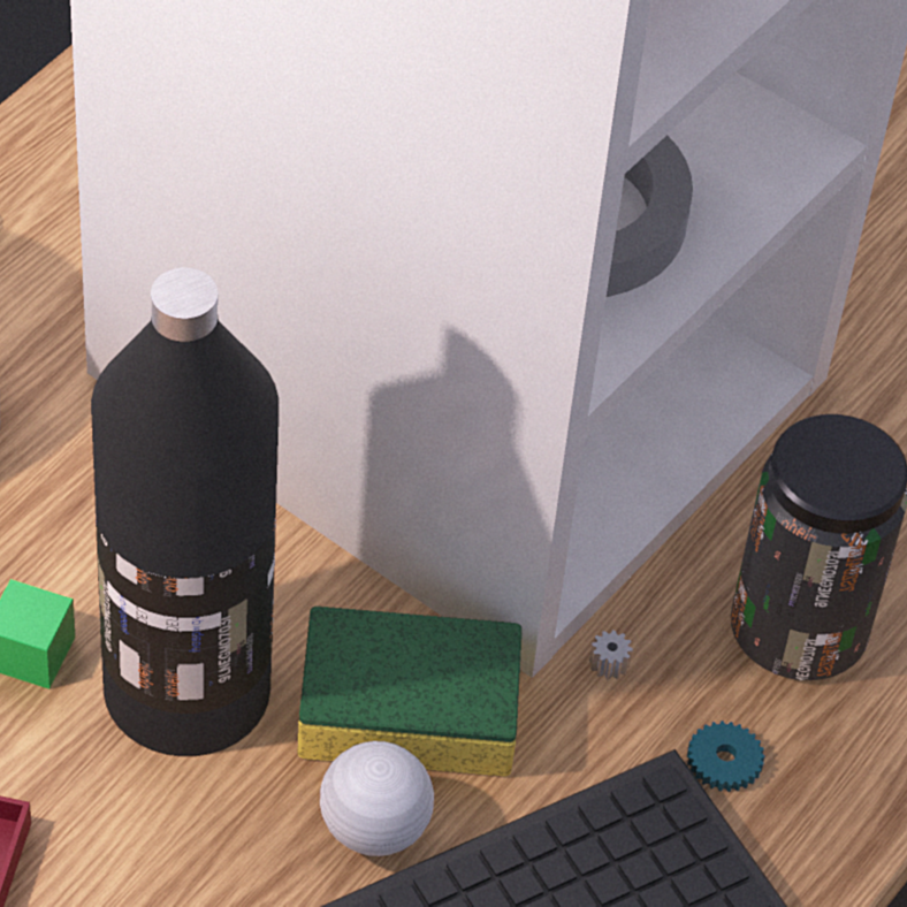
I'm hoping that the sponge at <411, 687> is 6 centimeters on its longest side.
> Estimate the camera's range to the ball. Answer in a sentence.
The z-distance from the camera to the ball is 156 centimeters.
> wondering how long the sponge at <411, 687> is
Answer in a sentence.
The span of the sponge at <411, 687> along its longest direction is 11 centimeters.
